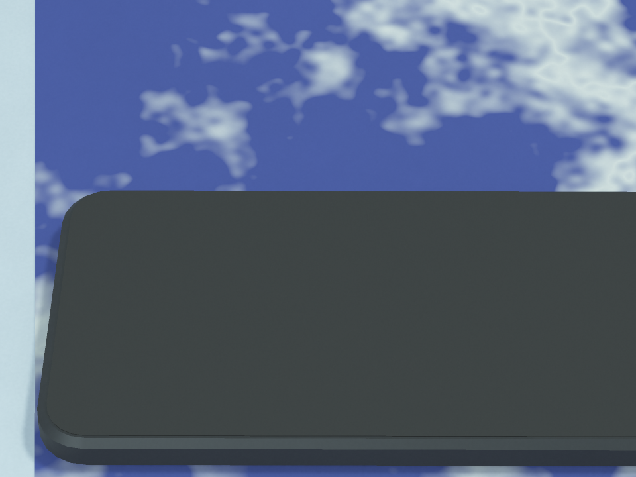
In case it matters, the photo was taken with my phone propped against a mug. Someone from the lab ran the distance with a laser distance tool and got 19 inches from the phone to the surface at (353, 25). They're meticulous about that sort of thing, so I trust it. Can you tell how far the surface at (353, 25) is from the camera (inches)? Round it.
19 inches
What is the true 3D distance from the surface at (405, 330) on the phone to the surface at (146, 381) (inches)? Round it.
approx. 2 inches
